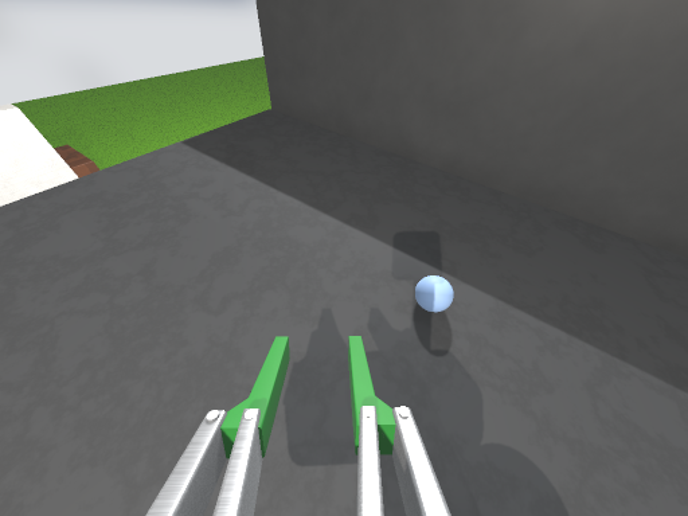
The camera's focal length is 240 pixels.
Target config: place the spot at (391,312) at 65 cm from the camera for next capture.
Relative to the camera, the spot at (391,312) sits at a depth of 27 cm.
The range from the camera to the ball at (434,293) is 25 cm.
